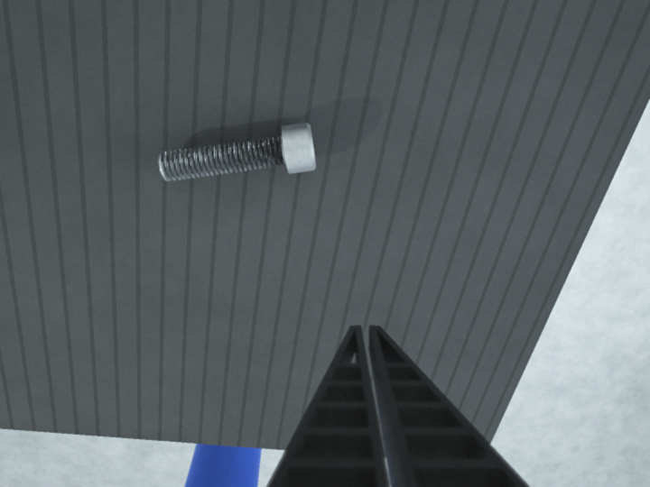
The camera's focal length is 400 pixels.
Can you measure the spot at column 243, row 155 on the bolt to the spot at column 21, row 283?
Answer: 16.7 cm
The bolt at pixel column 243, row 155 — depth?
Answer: 20.9 cm
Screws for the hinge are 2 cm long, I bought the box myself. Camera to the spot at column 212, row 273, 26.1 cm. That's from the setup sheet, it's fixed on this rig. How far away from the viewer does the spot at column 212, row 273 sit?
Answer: 26.1 cm
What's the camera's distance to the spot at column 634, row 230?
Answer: 117.3 cm
